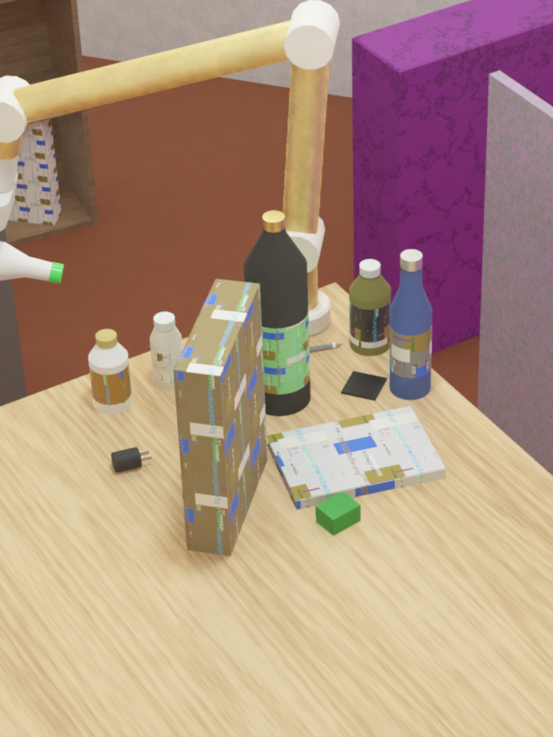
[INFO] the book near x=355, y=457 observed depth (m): 2.85
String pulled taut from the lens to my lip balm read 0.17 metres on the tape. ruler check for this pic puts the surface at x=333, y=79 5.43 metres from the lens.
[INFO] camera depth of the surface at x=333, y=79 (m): 5.43
